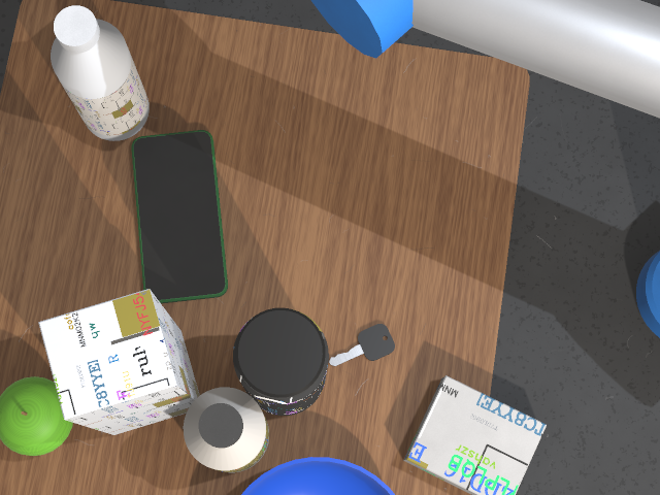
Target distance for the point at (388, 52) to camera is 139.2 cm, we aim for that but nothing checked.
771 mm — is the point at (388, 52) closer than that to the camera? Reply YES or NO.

NO.

